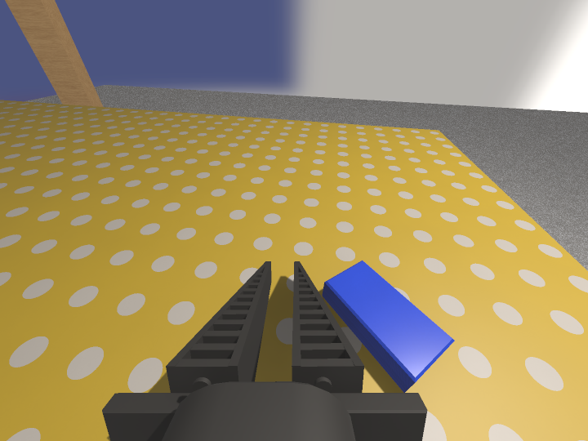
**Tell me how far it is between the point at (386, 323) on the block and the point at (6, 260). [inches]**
11 inches.

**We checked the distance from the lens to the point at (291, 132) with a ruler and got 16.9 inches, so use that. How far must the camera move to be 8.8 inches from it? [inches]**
8.1 inches.

